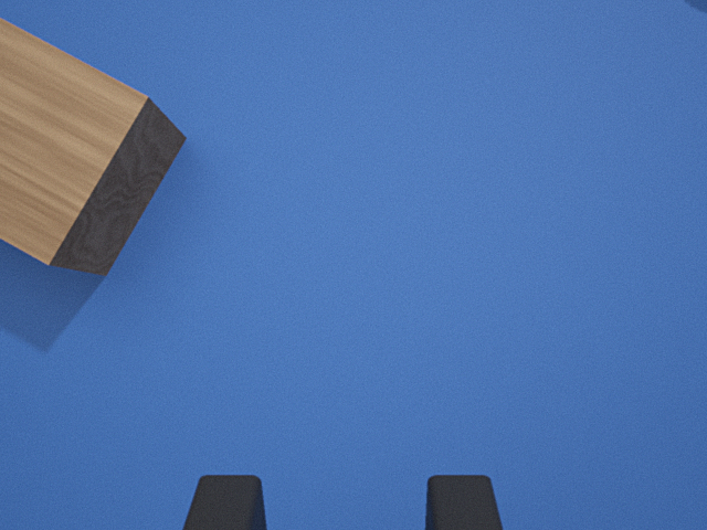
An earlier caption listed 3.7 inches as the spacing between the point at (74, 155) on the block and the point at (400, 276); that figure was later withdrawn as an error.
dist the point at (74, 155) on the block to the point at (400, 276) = 3.2 inches
